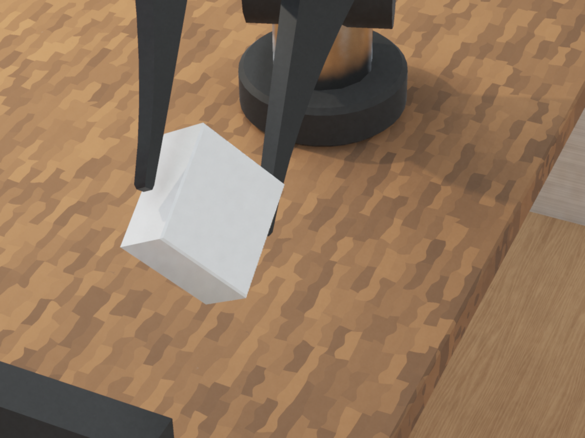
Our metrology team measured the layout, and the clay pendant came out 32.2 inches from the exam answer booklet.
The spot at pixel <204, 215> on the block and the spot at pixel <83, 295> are 17.2 inches apart.
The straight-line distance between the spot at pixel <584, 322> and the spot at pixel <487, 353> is 6 inches.
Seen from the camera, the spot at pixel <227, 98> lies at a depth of 46.1 inches.
